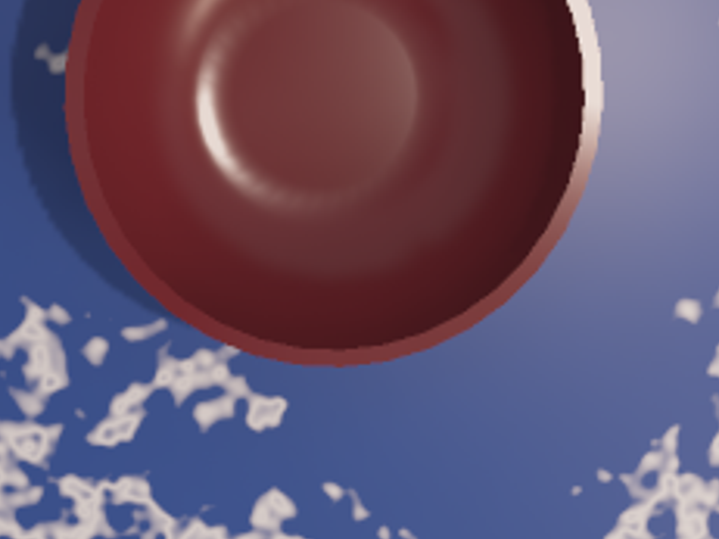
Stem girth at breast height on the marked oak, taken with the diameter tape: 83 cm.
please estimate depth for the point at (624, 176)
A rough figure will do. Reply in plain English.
The z-distance from the camera to the point at (624, 176) is 26 cm.
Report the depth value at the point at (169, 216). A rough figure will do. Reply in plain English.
Seen from the camera, the point at (169, 216) lies at a depth of 23 cm.
